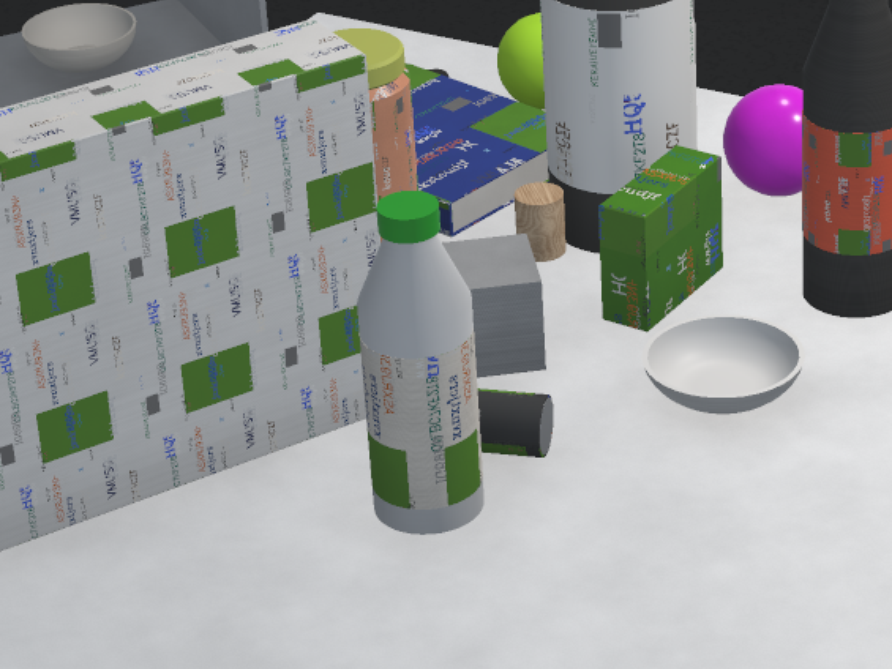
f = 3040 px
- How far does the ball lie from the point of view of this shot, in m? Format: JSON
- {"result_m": 1.78}
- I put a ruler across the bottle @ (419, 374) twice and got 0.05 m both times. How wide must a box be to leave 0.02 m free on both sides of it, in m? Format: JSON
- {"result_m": 0.09}
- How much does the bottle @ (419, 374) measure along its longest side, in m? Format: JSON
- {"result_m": 0.16}
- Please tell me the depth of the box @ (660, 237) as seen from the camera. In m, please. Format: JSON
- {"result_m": 1.53}
